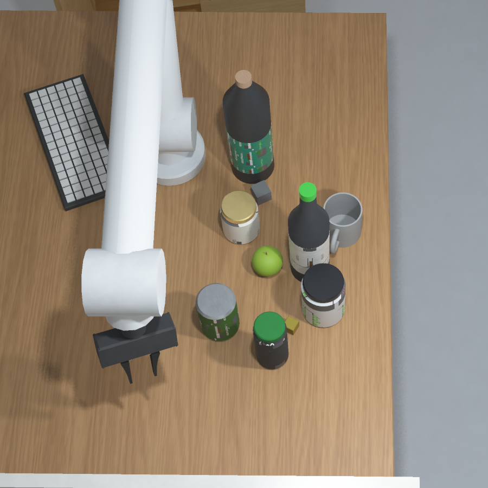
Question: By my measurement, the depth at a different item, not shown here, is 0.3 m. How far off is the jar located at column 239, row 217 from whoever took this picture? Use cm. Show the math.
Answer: Actual span ≈ 7.2 cm
Endpoints: (221, 219), (258, 214)
Span in pixels = √((258 - 221)² + (219 - 214)²) = 37 px
Focal length ≈ 1180 px
Distance = focal length · actual span / span in pixels = 1180 · 7.2 / 37 = 229.6 cm
